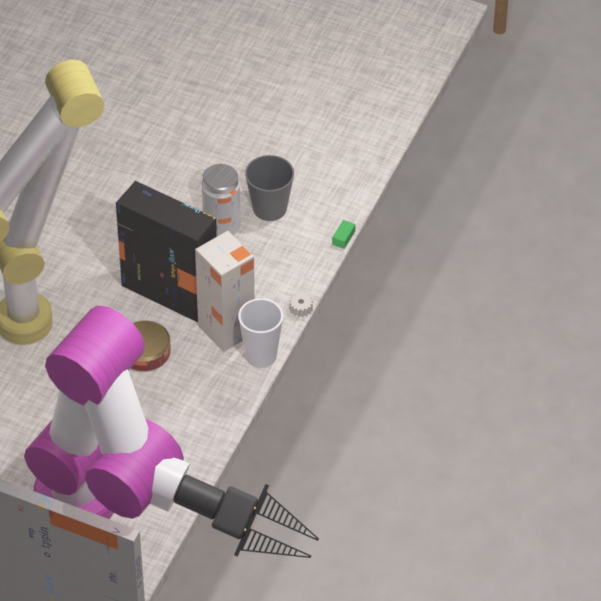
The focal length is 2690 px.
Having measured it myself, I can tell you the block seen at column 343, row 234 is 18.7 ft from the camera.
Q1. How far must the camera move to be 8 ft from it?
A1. 10.7 ft

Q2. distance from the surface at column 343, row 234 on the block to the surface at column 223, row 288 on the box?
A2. roughly 1.4 ft

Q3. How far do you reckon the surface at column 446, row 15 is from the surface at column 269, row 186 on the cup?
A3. roughly 2.3 ft

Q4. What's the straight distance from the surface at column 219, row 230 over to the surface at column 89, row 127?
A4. roughly 1.4 ft

